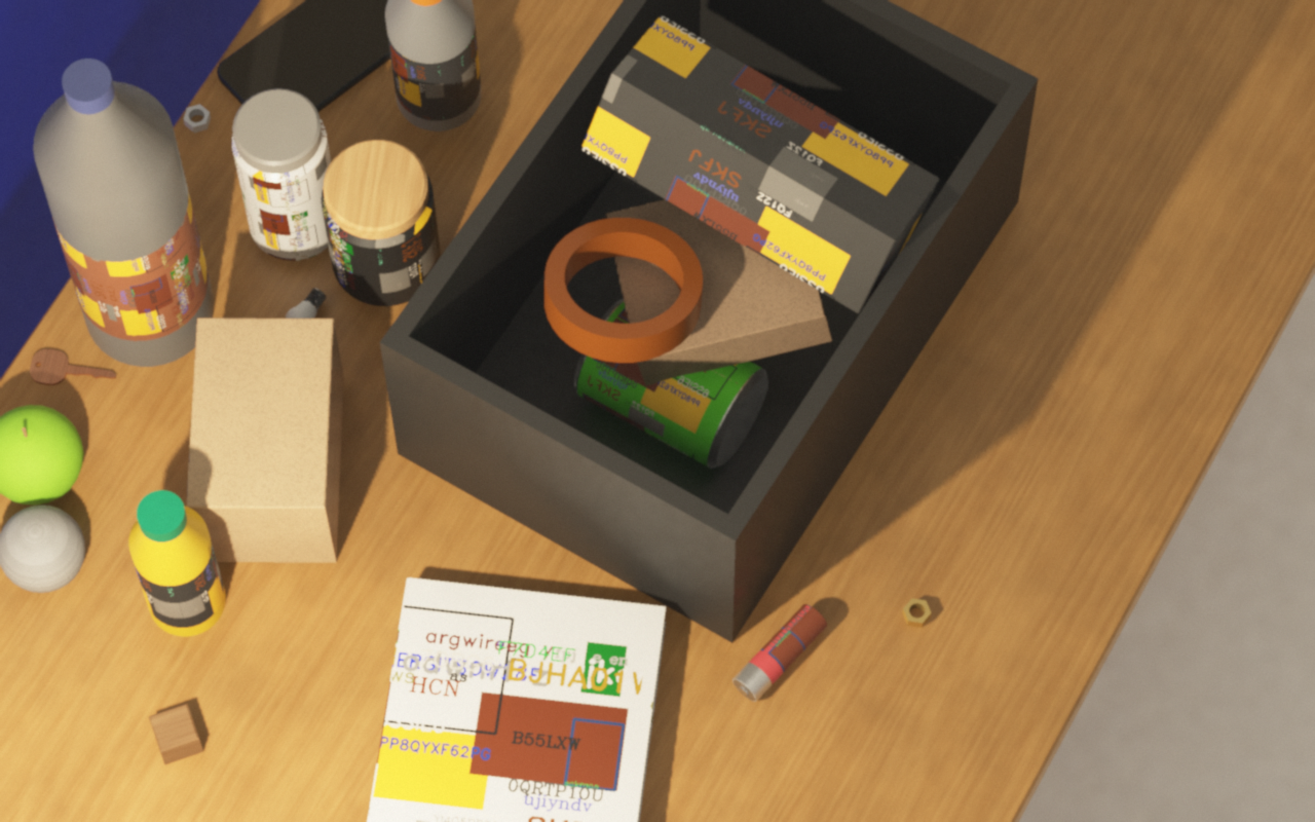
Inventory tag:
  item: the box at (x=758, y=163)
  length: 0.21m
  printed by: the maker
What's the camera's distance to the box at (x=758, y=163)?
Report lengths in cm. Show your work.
Actual size = 21.0 cm (from the question)
Opposite edges: (610, 76), (902, 248)
Size in the image = √((902 − 610)² + (248 − 76)²) = 339 px
Focal length ≈ 3970 px
Distance = focal length × actual size / size in the image = 3970 × 21.0 / 339 = 245.9 cm
